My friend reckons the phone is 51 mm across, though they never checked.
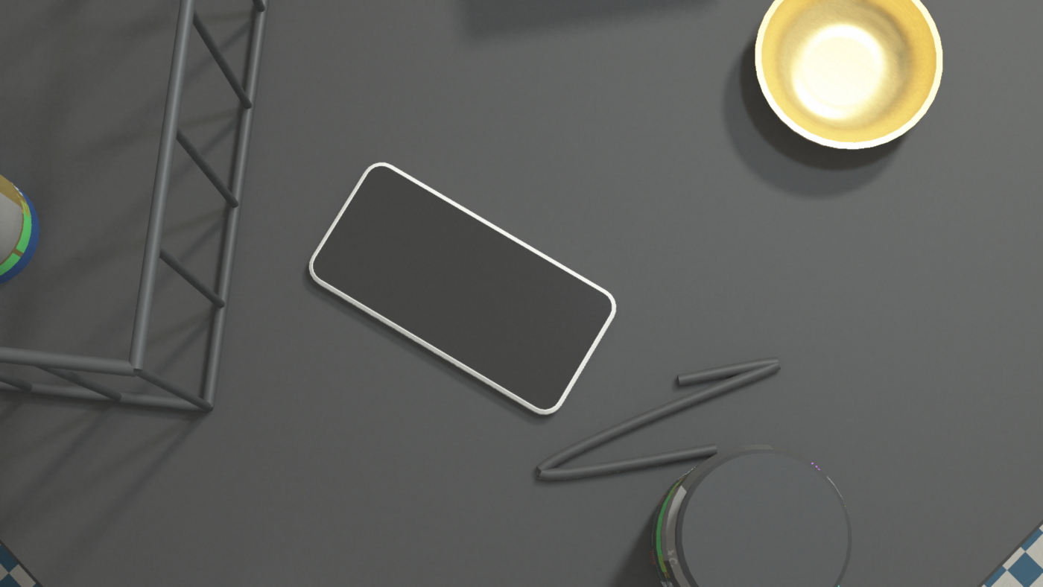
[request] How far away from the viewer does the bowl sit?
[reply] 921 mm
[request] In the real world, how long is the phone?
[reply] 147 mm
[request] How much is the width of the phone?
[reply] 71 mm
